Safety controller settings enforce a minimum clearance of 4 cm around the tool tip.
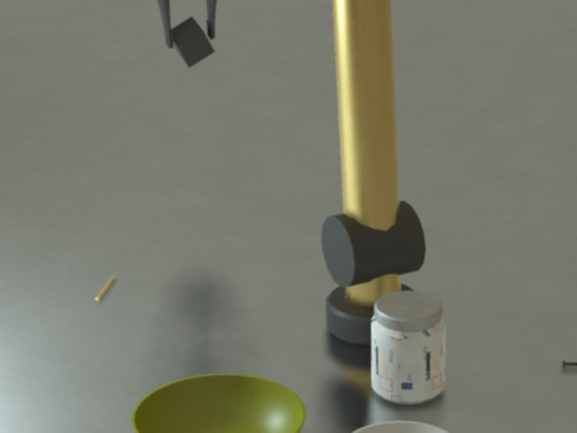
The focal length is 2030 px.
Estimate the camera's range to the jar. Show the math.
Physical size ≈ 12.0 cm
Endpoints: (408, 290), (408, 403)
Apparent size = 403 − 290 = 113 px
Distance from the camera = focal length × physical size ÷ apparent size = 2030 × 12.0 ÷ 113 = 215.6 cm
